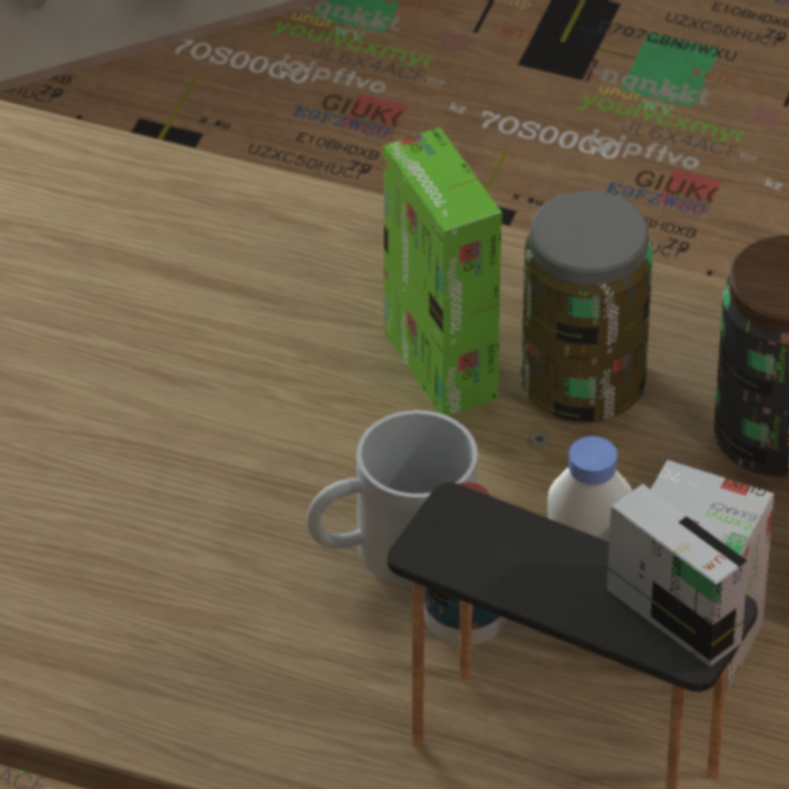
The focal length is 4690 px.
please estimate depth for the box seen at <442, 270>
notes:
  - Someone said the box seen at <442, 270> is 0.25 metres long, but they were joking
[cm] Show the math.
Actual size ≈ 19.5 cm
Opposite edges: (442, 130), (442, 414)
Apparent size = 414 - 130 = 284 px
Distance = focal length × actual size / apparent size = 4690 × 19.5 / 284 = 322.0 cm
